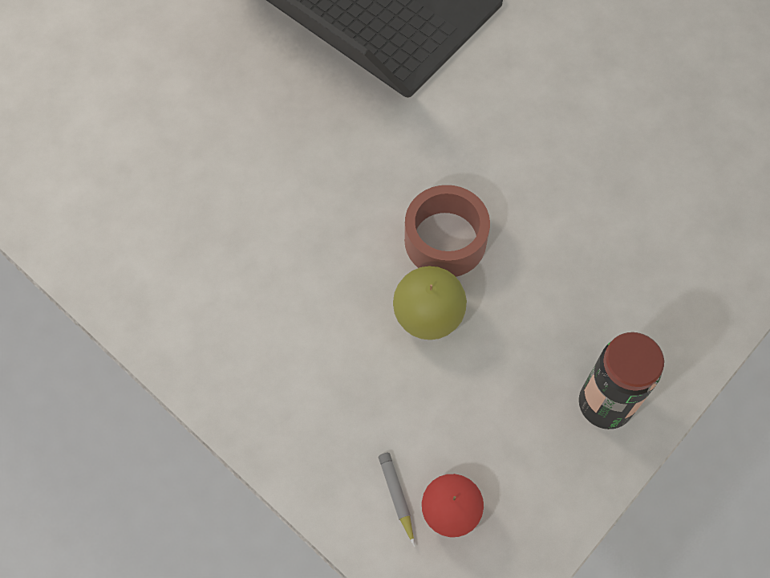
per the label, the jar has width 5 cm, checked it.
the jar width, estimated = 5 cm
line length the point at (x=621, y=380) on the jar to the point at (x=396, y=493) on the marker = 23 cm
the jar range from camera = 82 cm
